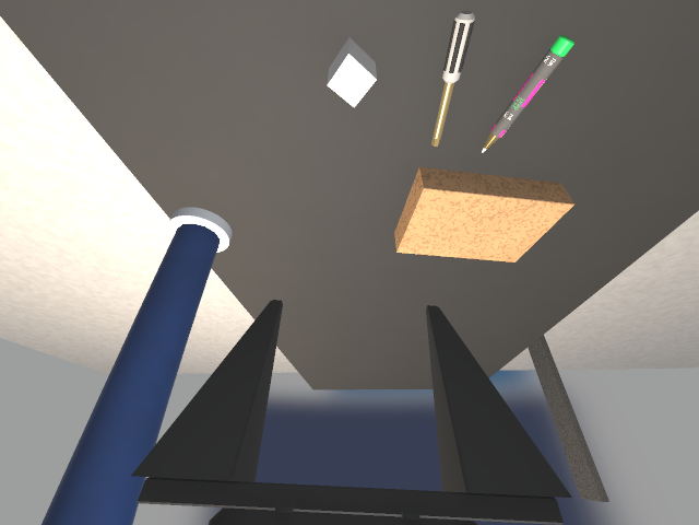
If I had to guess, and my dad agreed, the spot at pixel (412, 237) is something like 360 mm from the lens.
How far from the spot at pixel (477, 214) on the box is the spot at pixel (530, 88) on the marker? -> The Euclidean distance from the spot at pixel (530, 88) on the marker to the spot at pixel (477, 214) on the box measures 144 mm.
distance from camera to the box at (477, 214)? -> Along the camera's viewing axis, the box at (477, 214) is 375 mm out.
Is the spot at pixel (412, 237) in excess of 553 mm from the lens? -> no
